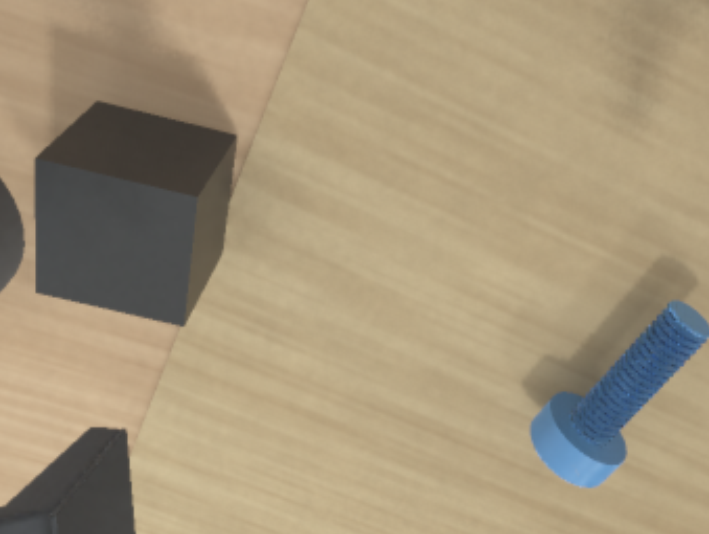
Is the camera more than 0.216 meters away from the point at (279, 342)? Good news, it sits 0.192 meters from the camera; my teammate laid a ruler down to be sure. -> No
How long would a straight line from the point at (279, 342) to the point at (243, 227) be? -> I get 0.028 meters.
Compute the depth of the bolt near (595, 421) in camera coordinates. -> The camera is 0.174 meters from the bolt near (595, 421).
